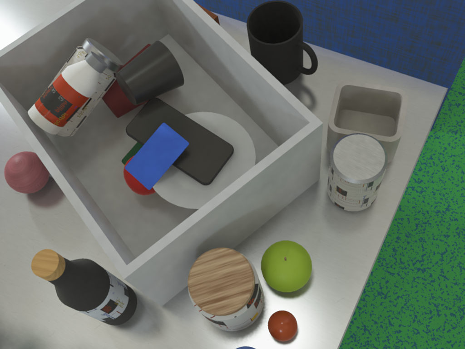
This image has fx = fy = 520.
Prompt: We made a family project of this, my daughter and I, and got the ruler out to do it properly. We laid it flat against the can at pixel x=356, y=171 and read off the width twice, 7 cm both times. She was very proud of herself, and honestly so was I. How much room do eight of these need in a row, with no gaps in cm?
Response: 56

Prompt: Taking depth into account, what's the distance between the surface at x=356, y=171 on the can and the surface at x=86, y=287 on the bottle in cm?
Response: 36.2

